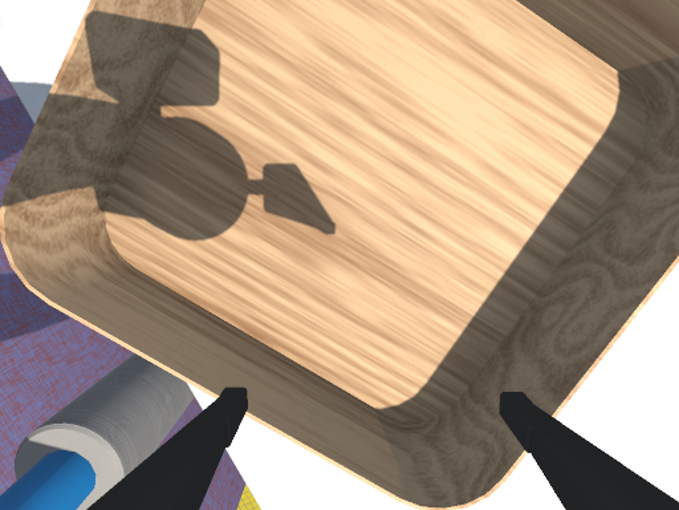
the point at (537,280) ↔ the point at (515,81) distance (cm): 15
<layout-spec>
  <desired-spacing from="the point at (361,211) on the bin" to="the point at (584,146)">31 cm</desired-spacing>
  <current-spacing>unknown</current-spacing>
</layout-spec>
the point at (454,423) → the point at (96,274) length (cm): 28
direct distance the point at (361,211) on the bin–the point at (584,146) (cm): 17
